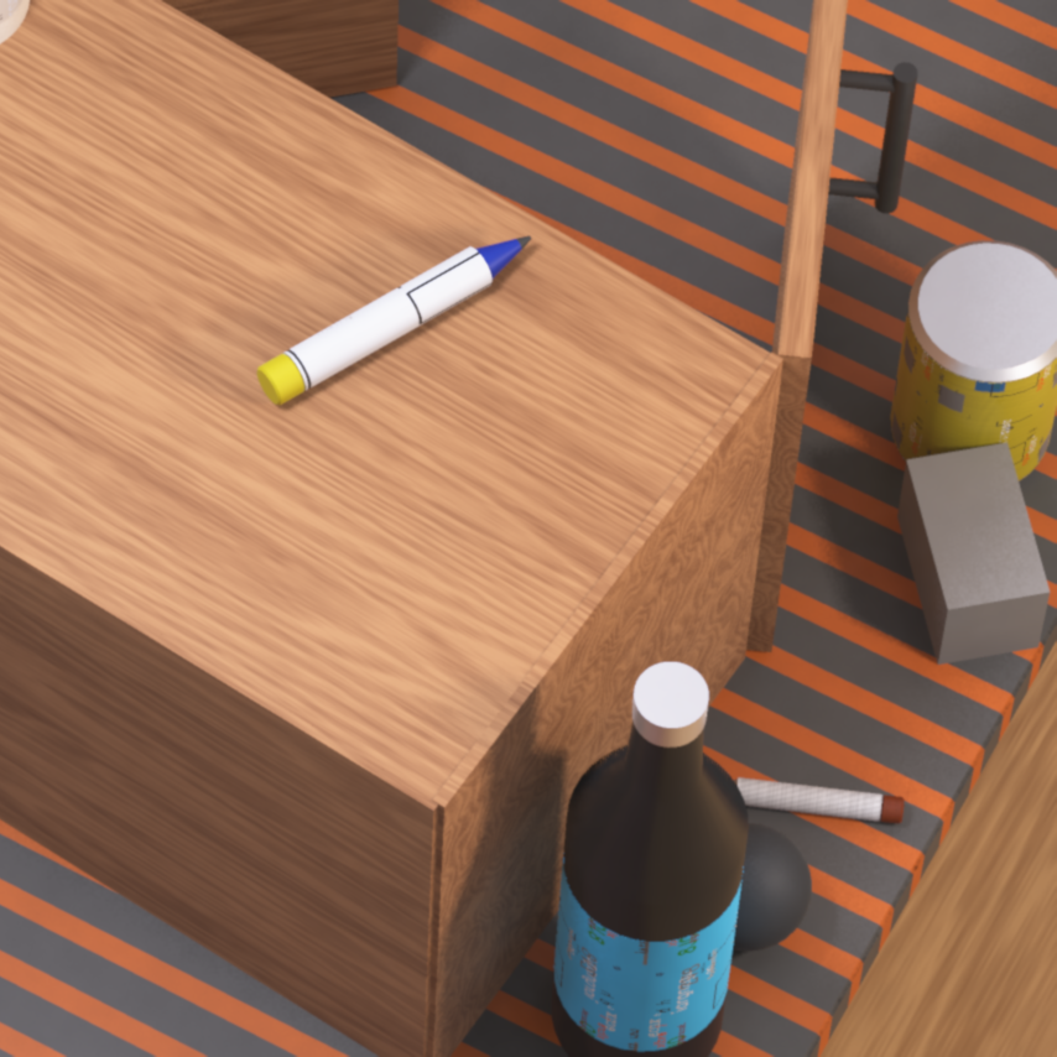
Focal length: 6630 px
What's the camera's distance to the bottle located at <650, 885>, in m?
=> ~2.74 metres.
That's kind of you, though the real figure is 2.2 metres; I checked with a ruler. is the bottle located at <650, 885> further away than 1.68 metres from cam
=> Yes.
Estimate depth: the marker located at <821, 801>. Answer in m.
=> ~2.38 metres.
